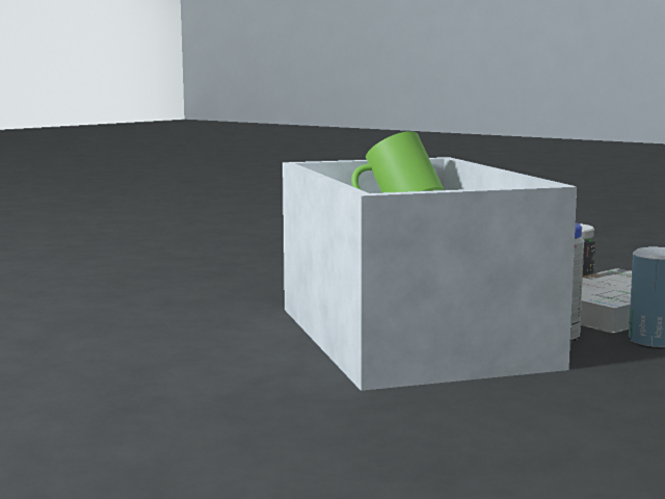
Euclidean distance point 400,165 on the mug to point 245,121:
499.7 cm.
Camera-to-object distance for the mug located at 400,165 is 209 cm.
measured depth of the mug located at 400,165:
209 cm.
